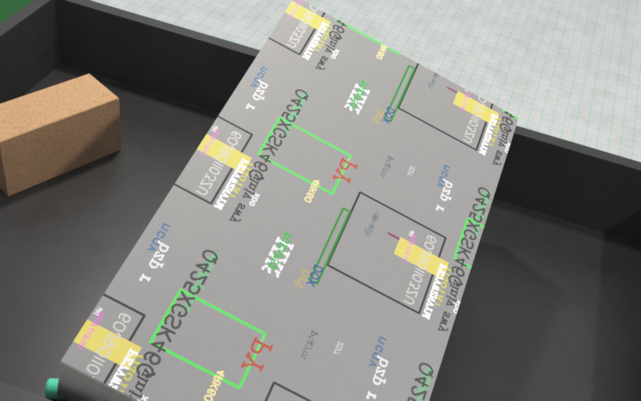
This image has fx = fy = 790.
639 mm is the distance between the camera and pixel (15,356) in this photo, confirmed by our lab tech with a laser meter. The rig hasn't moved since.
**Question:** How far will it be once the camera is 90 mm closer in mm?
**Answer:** 549 mm

